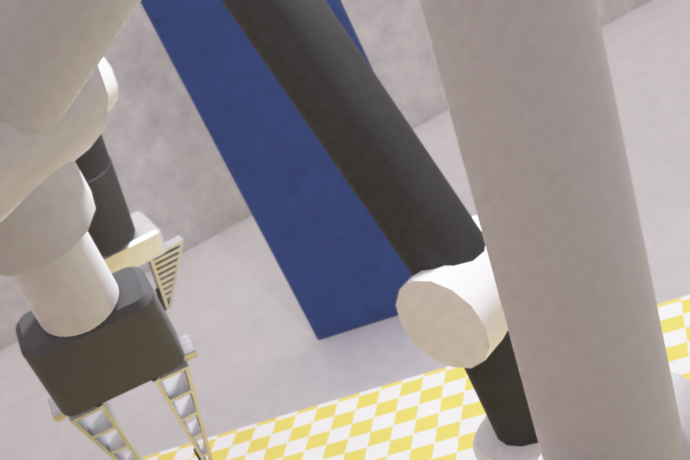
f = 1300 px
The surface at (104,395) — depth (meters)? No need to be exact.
0.72 meters.

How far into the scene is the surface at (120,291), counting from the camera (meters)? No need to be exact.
0.7 meters.

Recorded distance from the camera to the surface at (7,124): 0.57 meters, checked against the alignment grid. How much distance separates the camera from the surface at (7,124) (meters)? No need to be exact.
0.57 meters.

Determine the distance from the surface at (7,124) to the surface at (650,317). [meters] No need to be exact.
0.3 meters.

